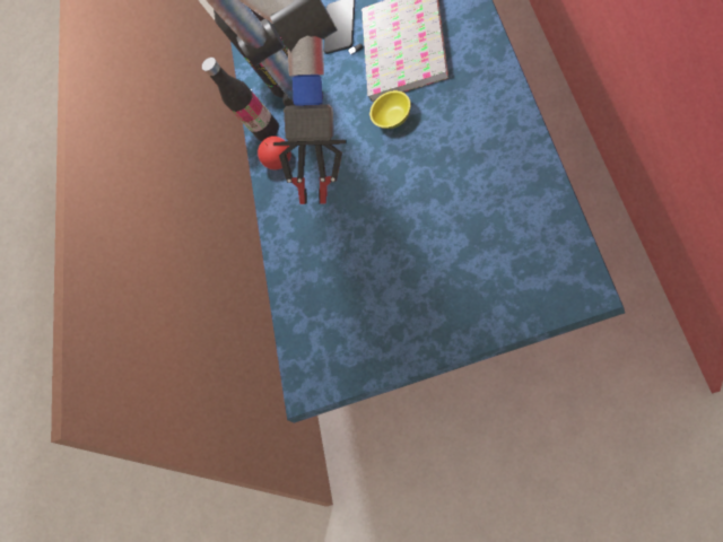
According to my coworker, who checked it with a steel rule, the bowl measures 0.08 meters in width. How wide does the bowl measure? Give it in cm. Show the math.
True size: about 8.0 cm, as given
No estimate is needed, so the answer is 8.0 cm.
